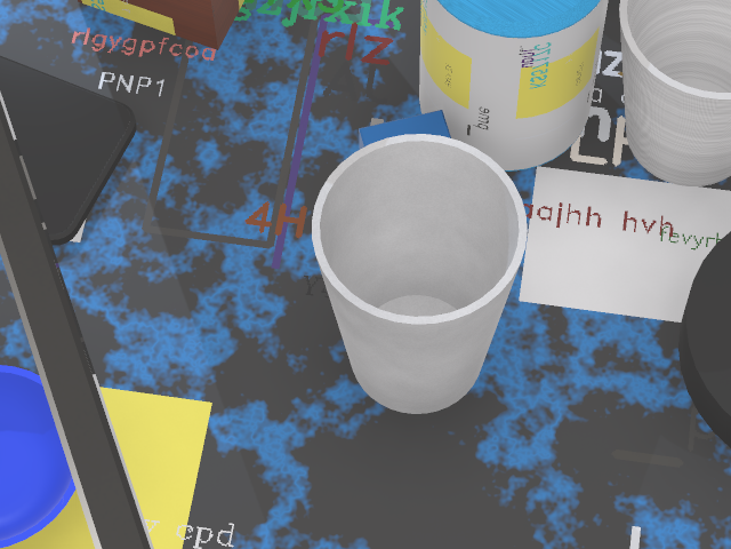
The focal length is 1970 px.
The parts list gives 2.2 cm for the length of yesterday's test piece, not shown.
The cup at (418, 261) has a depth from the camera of 78.9 cm.
